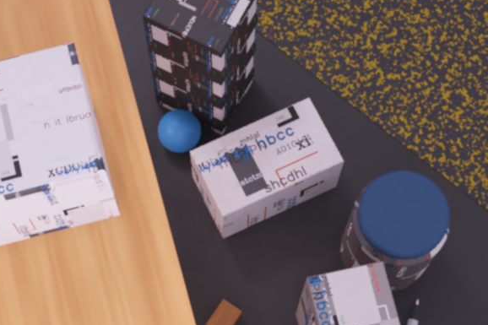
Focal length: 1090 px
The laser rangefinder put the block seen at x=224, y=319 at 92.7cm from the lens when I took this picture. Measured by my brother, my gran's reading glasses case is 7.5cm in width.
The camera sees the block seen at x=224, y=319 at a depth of 92.7cm.
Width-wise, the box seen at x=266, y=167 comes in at 12.1cm.
